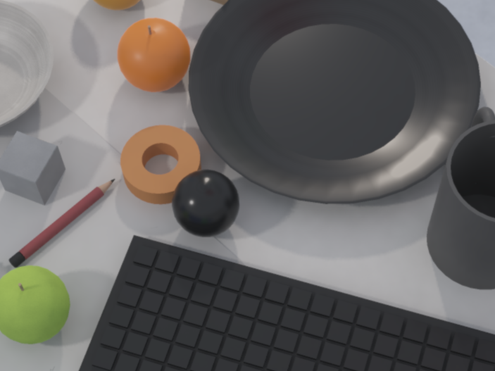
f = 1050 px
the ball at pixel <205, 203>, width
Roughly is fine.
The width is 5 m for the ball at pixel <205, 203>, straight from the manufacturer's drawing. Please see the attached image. That 5 m doesn't fit this picture. I'd estimate 5 cm.
